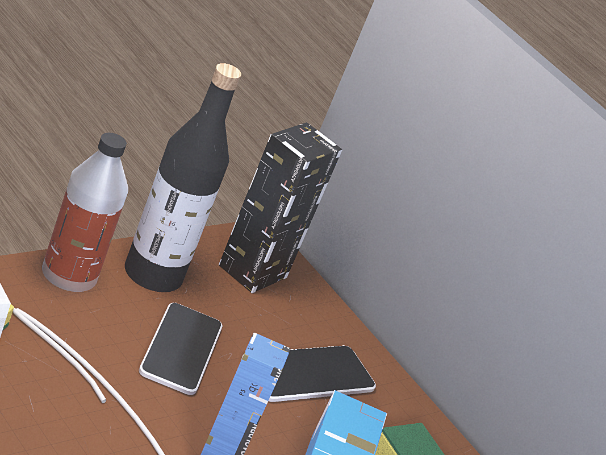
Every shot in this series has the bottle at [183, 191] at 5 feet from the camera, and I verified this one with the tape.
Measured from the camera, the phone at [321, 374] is 5 feet away.
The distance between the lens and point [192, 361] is 5 feet.
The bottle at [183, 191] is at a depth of 5 feet.
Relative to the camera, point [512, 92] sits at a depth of 5 feet.
